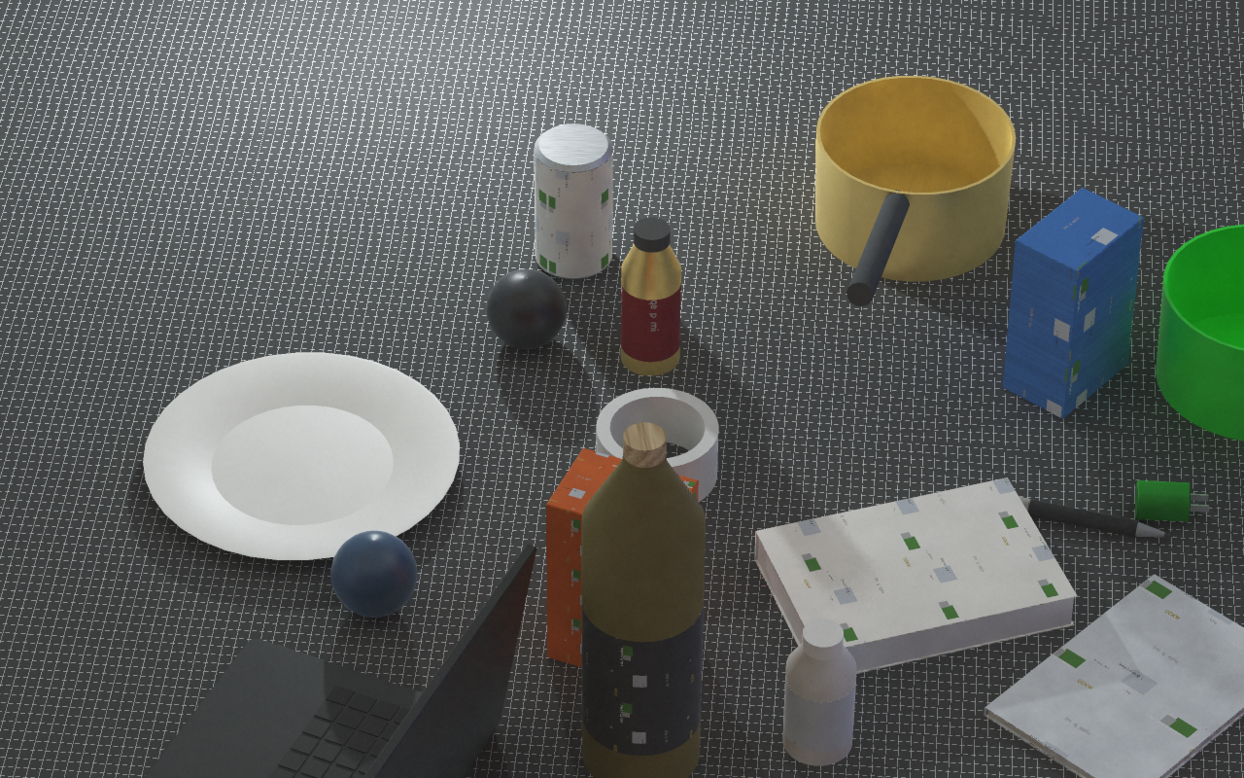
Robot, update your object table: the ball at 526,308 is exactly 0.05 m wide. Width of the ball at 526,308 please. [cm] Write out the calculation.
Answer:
Real span ≈ 5.0 cm (from the question)
There's nothing to calculate: the width is 5.0 cm.
